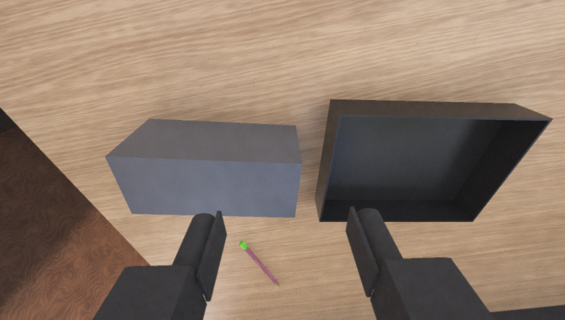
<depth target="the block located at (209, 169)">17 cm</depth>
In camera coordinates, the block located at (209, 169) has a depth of 17 cm.
